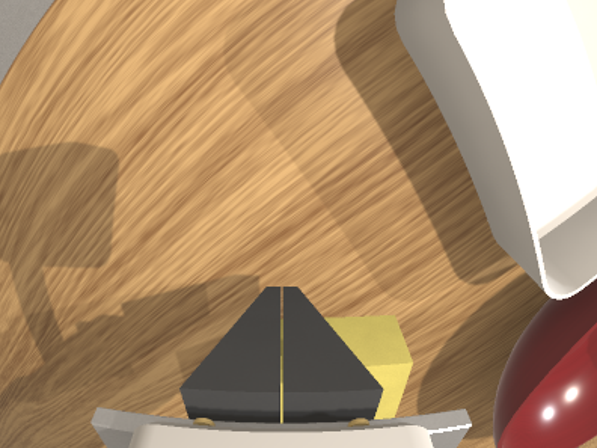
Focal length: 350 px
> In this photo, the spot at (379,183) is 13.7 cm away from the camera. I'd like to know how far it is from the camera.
13.7 cm.
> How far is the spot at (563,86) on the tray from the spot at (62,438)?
42.3 cm.
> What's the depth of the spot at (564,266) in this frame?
12.6 cm.
